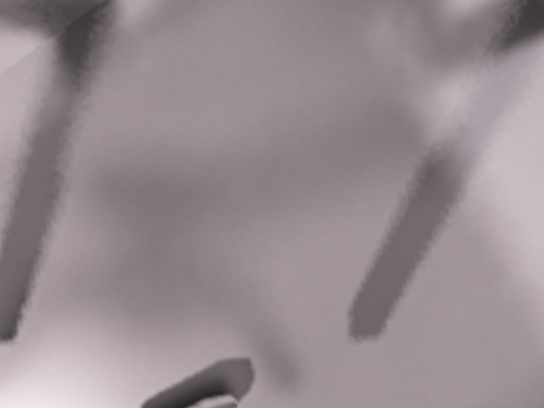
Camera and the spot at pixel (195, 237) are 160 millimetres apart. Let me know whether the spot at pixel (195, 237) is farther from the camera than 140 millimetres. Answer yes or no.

Yes.

